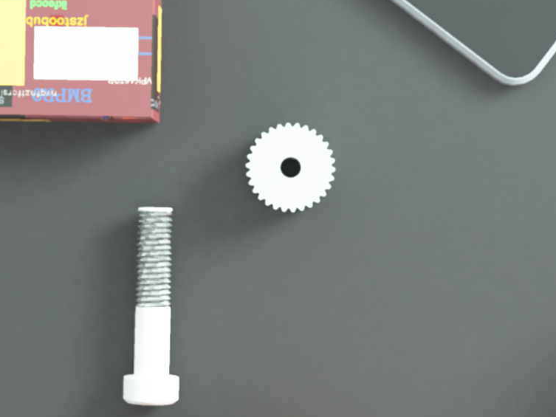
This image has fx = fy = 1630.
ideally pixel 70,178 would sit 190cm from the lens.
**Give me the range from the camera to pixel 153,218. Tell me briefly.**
Estimated at 55.5cm.

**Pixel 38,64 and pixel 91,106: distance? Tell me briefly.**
Estimated: 2.2cm.

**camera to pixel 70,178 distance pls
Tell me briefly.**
About 56.7cm from the camera.

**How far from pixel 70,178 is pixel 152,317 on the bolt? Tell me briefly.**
I'd say 5.8cm.

